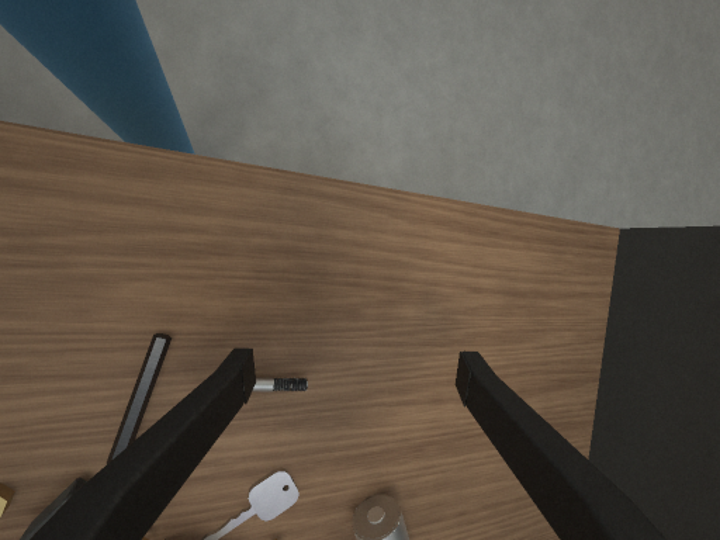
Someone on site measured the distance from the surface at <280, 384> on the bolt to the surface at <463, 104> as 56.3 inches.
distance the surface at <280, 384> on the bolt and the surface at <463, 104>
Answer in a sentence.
As the crow flies, the surface at <280, 384> on the bolt to the surface at <463, 104> is 56.3 inches.
